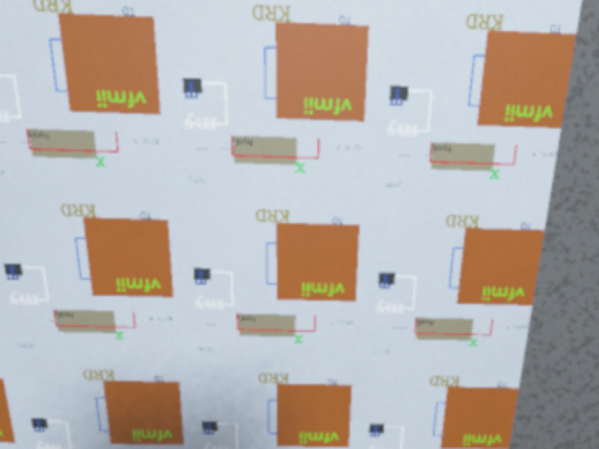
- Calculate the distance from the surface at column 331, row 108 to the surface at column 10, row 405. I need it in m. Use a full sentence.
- Measured point to point, the surface at column 331, row 108 and the surface at column 10, row 405 are 0.137 meters apart.
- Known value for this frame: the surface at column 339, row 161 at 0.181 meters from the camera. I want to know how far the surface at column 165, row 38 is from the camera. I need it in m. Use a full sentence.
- The range from the camera to the surface at column 165, row 38 is 0.172 meters.
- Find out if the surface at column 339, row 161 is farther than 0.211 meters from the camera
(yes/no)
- no
